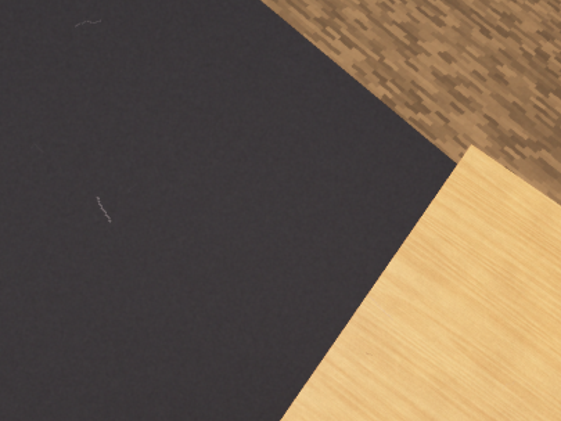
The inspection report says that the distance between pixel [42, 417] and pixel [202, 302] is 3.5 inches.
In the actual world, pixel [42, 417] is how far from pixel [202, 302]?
3.5 inches

